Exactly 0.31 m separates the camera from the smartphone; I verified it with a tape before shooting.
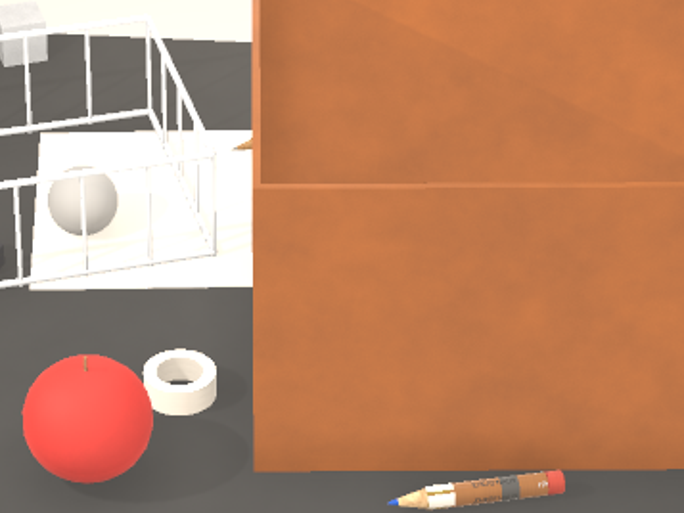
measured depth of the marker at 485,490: 2.02 m.
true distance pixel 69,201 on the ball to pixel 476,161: 0.29 m.
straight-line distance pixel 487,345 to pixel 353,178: 0.31 m.
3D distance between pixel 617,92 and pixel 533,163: 0.08 m.
